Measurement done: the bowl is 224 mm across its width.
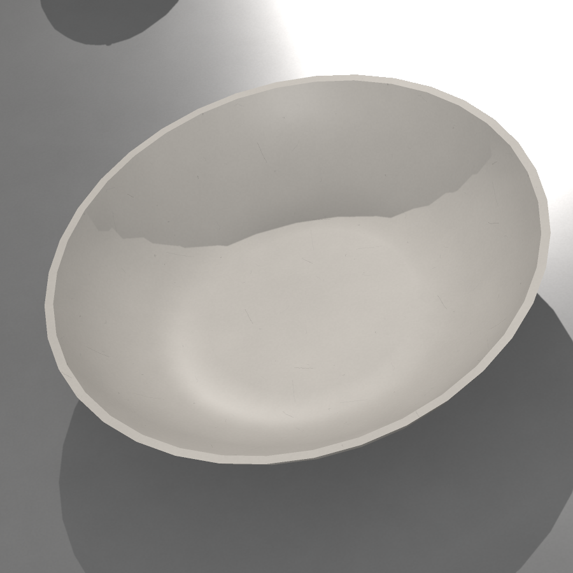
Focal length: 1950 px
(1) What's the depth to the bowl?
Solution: 897 mm
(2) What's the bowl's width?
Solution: 224 mm
